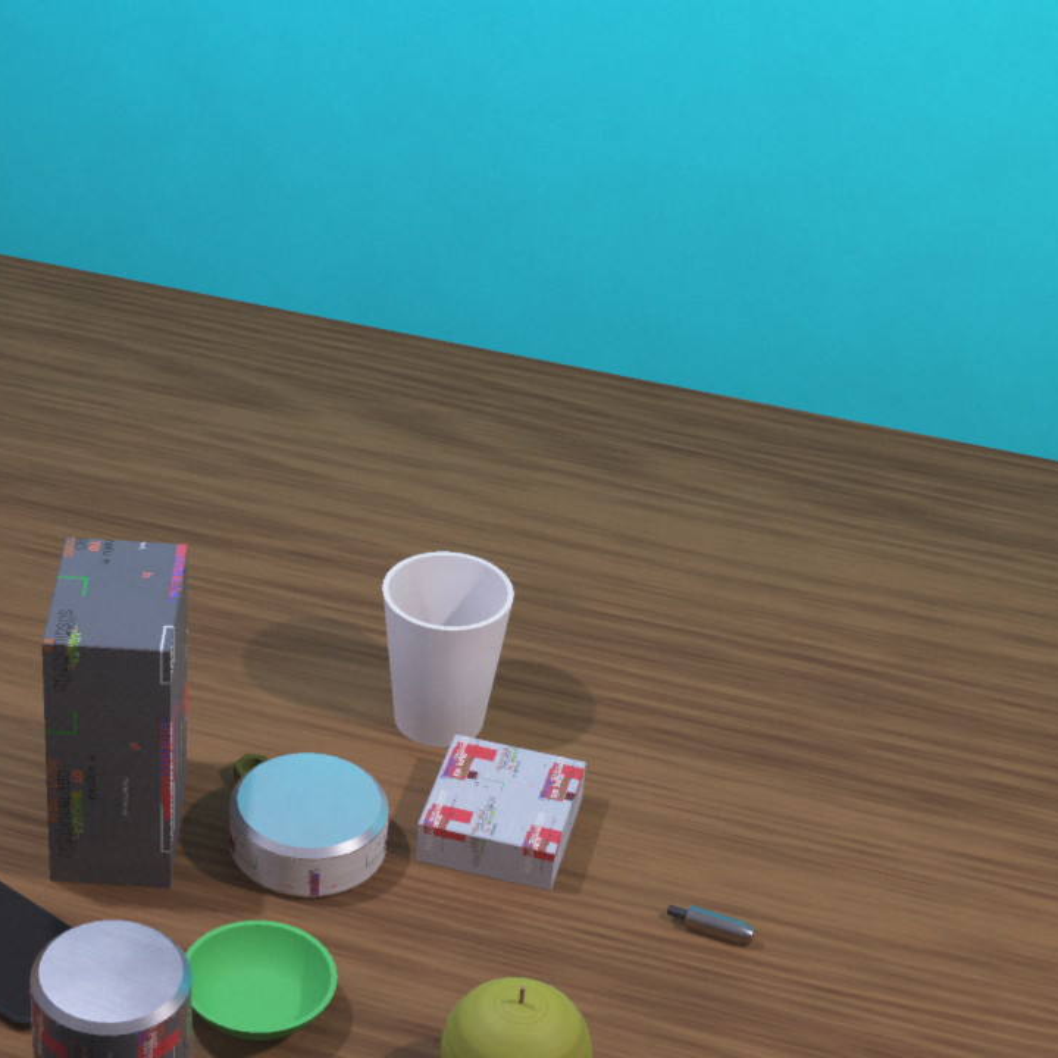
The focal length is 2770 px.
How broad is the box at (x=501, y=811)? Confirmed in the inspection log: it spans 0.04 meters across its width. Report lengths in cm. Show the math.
Physical size = 4.0 cm (given)
No estimate is needed, so the answer is 4.0 cm.
